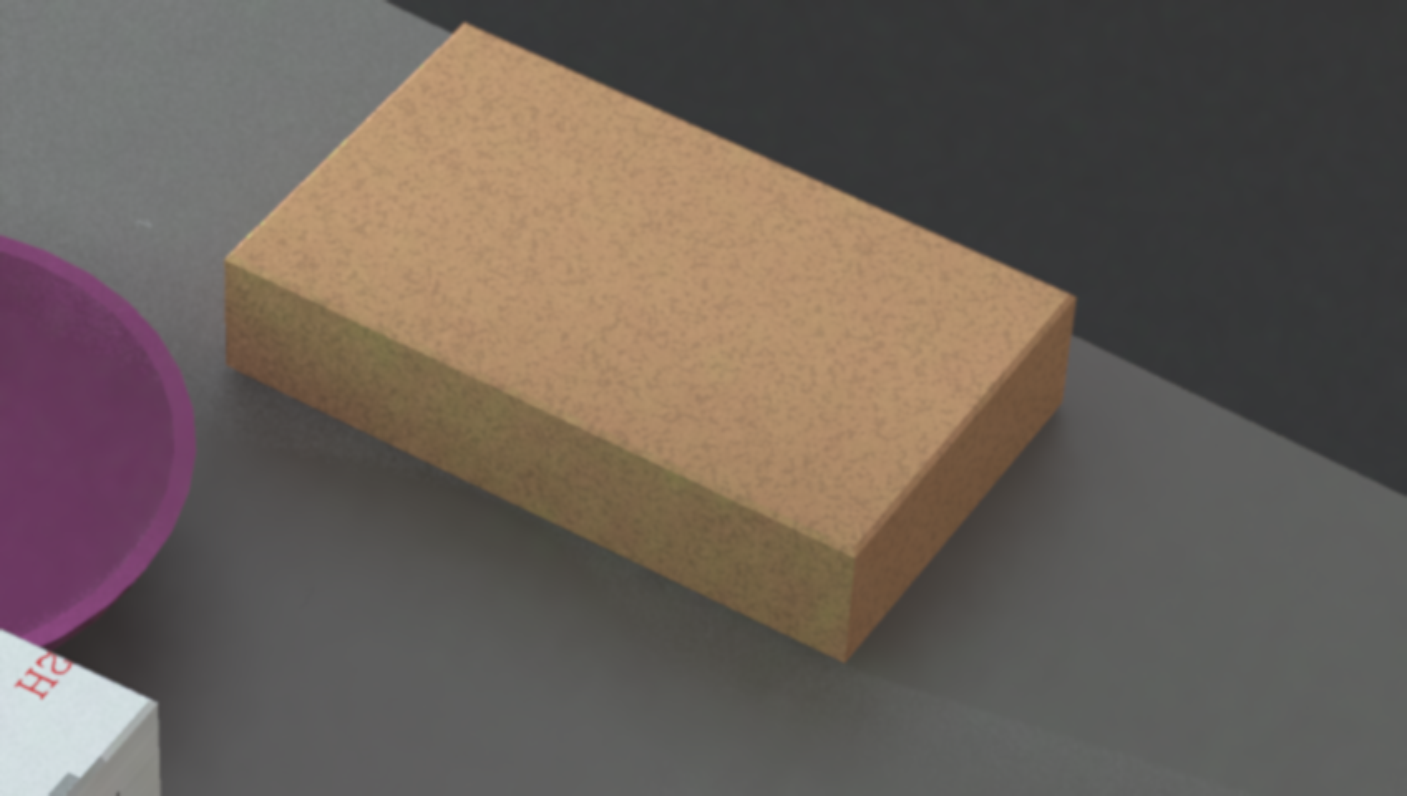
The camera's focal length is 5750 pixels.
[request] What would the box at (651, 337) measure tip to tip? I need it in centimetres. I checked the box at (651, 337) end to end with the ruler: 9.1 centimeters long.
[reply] Using the given value, 9.1 centimeters.
